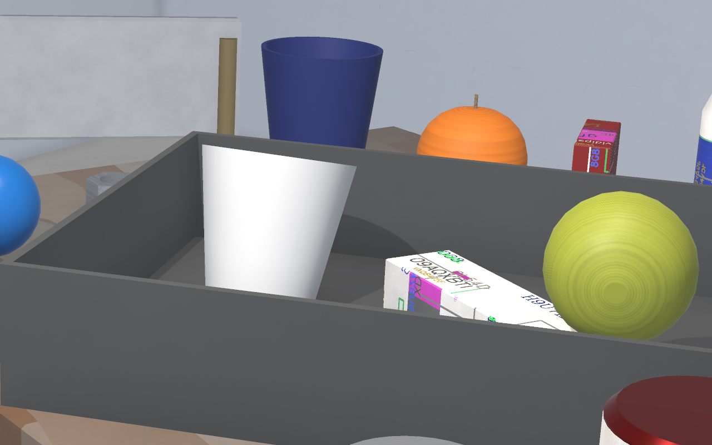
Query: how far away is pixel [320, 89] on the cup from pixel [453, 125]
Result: 3.9in
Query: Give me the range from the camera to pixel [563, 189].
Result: 39.1in
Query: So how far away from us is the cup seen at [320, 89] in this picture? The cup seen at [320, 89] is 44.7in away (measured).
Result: 44.7in
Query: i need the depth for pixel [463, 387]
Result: 28.6in
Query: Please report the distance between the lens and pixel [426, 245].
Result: 40.3in
